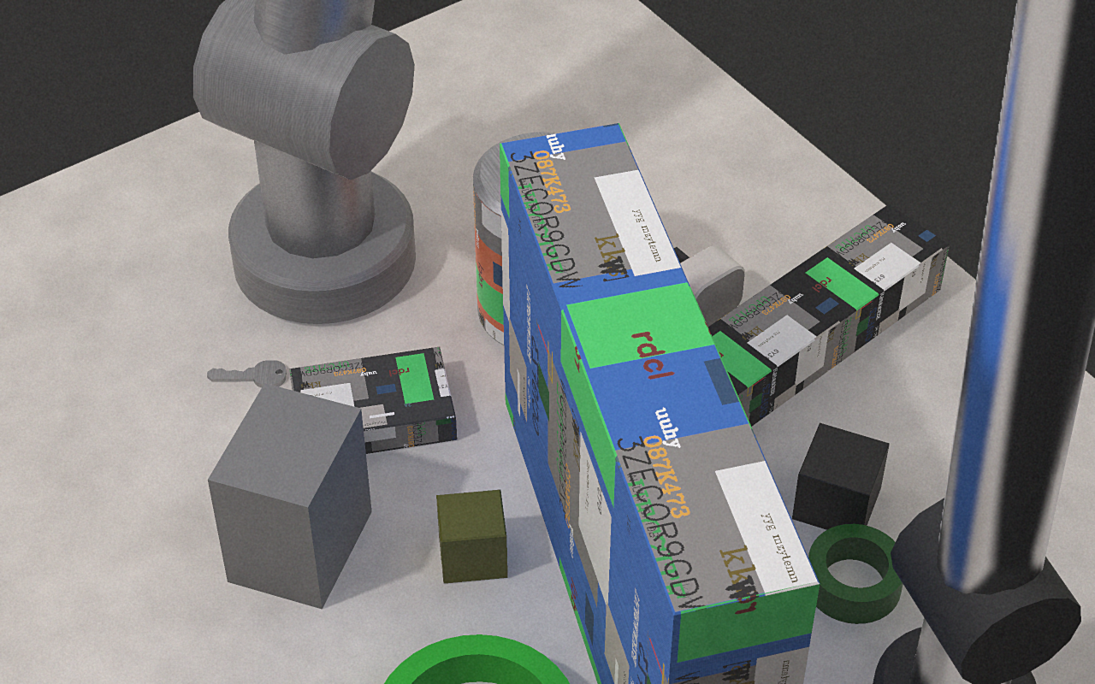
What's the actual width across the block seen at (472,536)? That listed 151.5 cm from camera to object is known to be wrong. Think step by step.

Depth: about 101.4 cm
Edge pixels: (439, 539), (505, 533)
Span in pixels = sqrt((505 - 439)^2 + (539 - 533)^2) = 66 px
Focal length: about 2010 px
Real span = depth * span in pixels / focal length = 101.4 * 66 / 2010 = 3.3 cm
